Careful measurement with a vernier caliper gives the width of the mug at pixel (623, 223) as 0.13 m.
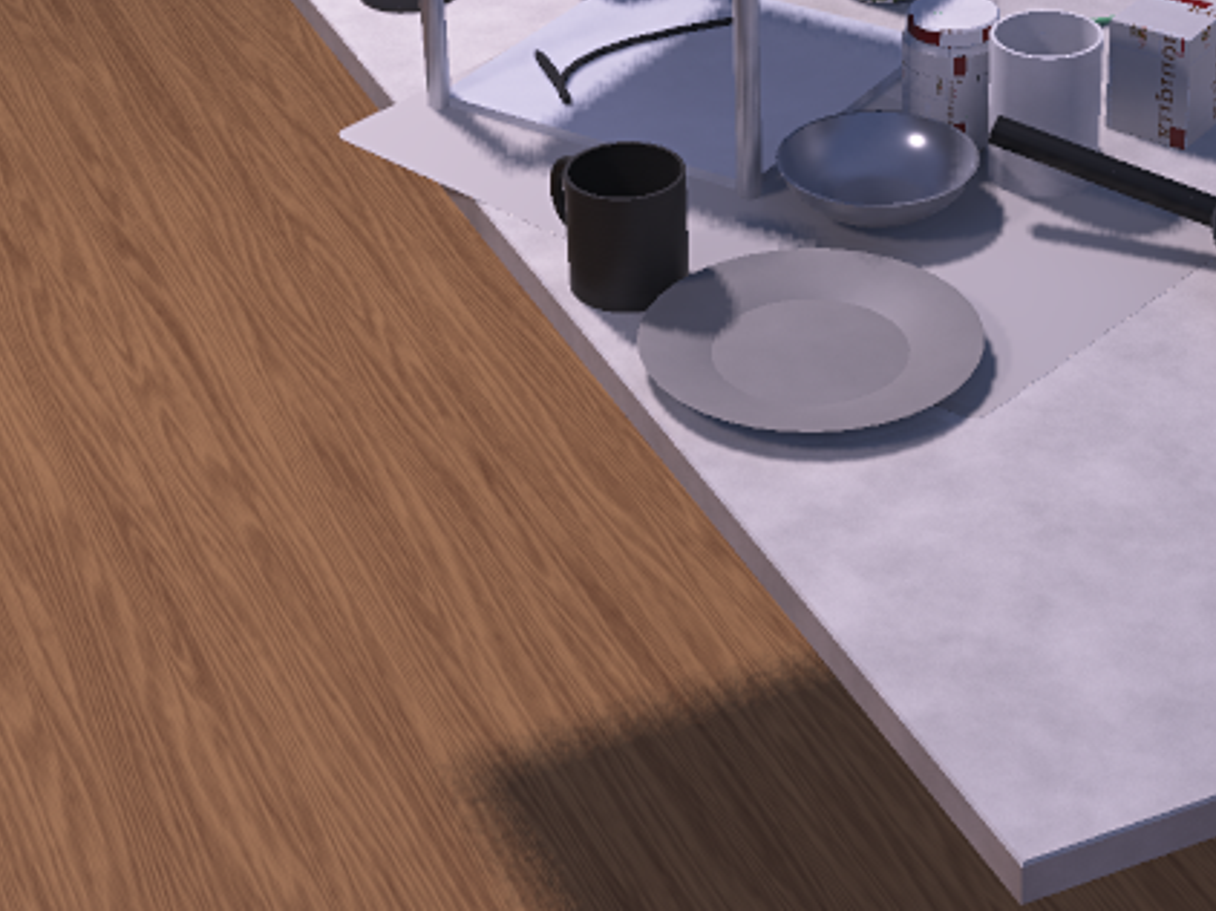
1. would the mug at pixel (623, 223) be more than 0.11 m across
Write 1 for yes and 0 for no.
1
